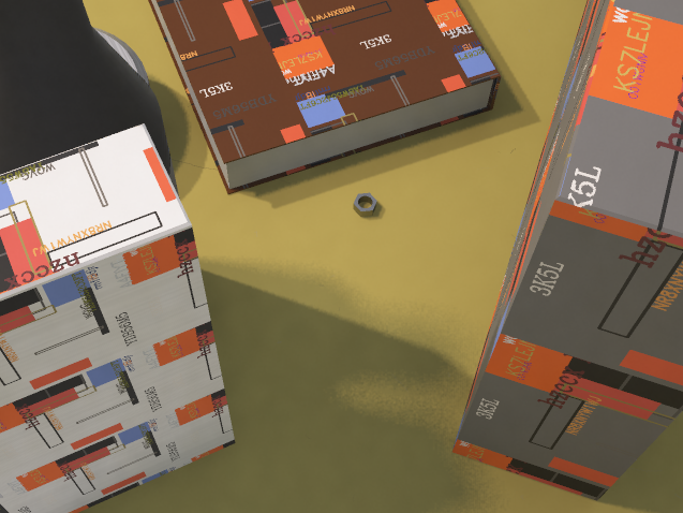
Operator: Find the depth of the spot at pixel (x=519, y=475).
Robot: 41.8 cm
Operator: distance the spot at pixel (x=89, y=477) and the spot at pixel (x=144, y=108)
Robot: 14.5 cm
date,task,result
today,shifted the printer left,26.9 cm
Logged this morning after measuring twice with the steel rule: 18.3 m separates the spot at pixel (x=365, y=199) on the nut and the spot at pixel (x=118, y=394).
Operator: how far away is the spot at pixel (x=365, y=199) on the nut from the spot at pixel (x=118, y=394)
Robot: 18.3 m can't be right. It looks like about 18.3 cm.
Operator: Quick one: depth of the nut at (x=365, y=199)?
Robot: 47.6 cm
